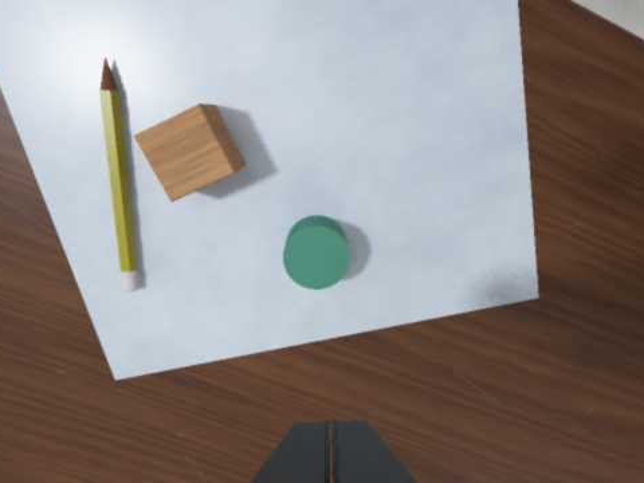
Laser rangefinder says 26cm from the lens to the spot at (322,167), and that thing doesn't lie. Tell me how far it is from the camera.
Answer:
26cm
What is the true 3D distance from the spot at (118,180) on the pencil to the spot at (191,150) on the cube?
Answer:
5.9cm
